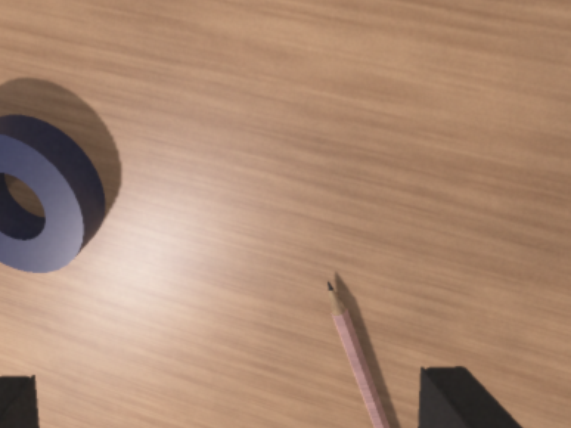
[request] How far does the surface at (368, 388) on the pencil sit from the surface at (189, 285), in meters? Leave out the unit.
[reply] 0.088
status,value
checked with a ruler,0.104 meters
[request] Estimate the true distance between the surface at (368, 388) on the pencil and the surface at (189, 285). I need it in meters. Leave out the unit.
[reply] 0.104
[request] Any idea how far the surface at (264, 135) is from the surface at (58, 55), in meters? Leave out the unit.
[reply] 0.098
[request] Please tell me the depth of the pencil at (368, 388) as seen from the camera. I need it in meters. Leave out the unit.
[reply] 0.296
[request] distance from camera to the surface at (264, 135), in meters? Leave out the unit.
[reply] 0.246
